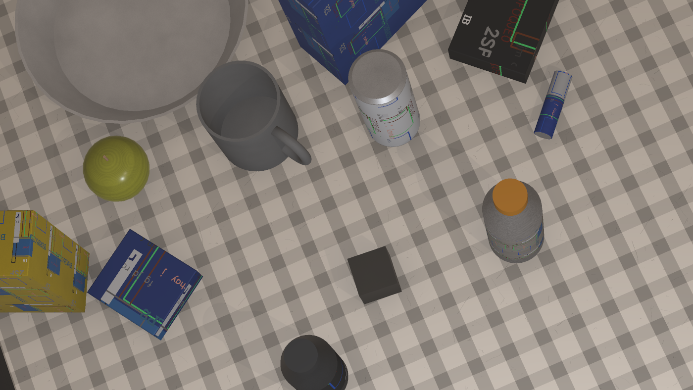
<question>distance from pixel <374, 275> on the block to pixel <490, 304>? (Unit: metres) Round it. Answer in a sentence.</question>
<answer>I'd say 0.1 meters.</answer>
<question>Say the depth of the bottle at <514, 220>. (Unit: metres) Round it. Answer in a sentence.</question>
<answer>Its depth is about 1.3 meters.</answer>
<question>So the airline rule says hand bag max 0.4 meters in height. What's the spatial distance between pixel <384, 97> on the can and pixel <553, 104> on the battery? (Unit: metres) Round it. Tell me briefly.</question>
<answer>Just about 0.2 meters.</answer>
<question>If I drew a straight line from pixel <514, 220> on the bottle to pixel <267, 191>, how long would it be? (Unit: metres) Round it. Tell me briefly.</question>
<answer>Just about 0.3 meters.</answer>
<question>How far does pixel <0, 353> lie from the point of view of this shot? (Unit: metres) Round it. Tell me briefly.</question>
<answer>Roughly 2.1 meters.</answer>
